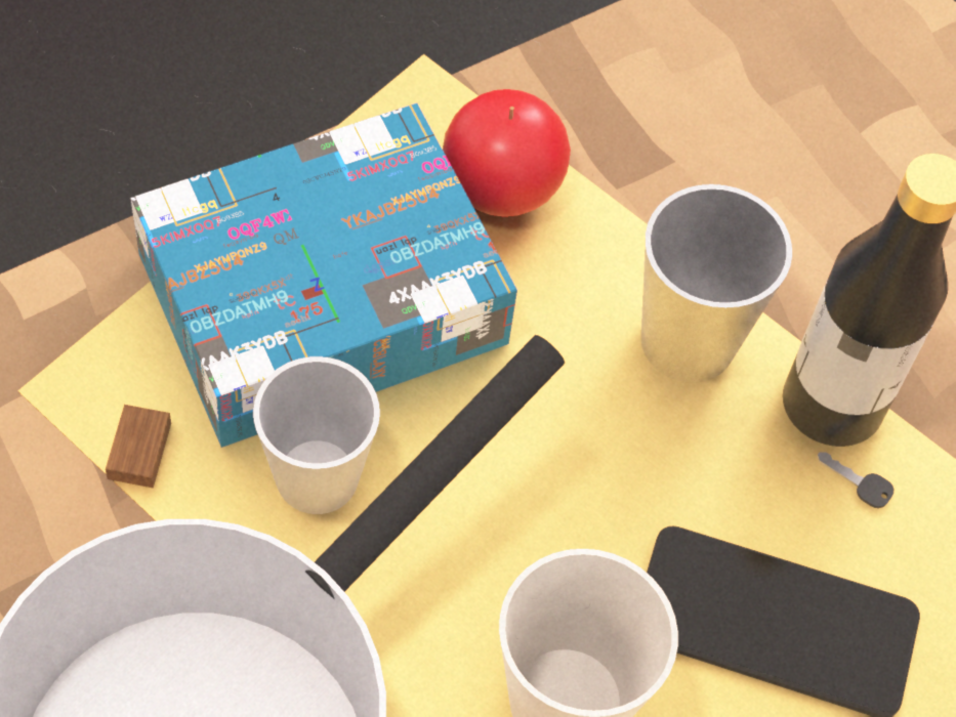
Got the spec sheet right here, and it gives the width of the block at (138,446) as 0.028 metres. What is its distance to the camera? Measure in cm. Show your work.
Actual size = 2.8 cm (from the question)
Edge pixels: (114, 439), (161, 452)
Apparent size = √((161 - 114)² + (452 - 439)²) = 49 px
Focal length ≈ 2000 px
Depth = focal length · actual size / apparent size = 2000 · 2.8 / 49 = 114.3 cm
